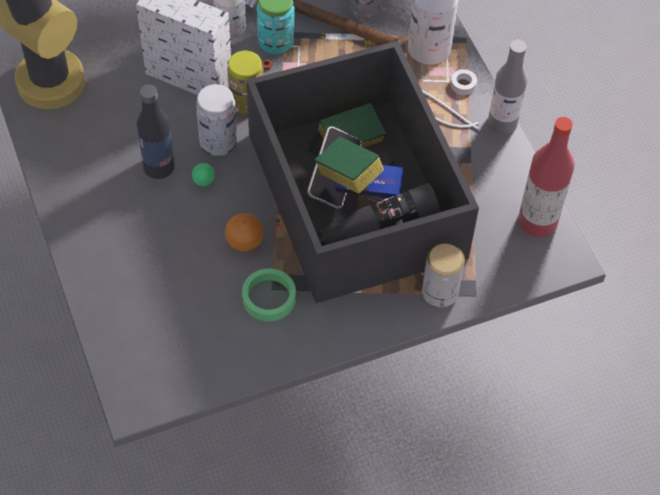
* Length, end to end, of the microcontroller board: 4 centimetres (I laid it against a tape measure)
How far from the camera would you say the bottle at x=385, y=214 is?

It's 253 centimetres away.

